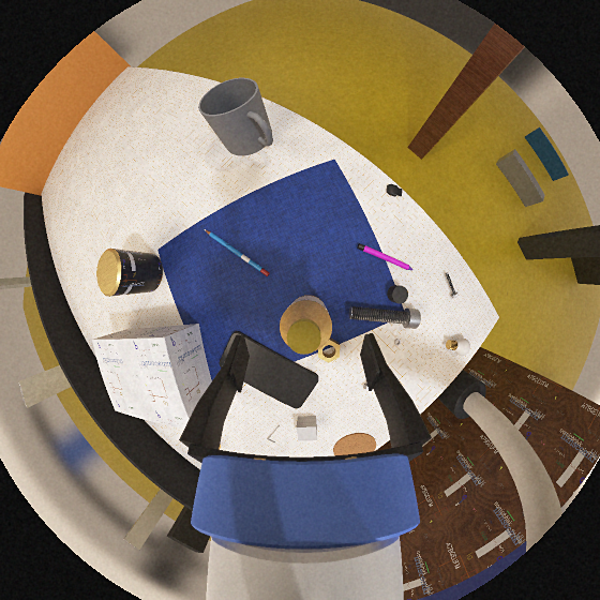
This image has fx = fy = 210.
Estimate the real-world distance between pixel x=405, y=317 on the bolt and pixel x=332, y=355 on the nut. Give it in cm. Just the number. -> 12
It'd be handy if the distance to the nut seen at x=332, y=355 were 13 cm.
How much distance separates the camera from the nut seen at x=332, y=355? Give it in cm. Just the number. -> 31
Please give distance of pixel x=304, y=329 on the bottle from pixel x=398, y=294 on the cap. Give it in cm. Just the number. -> 18
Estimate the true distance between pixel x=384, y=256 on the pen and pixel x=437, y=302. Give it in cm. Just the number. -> 13
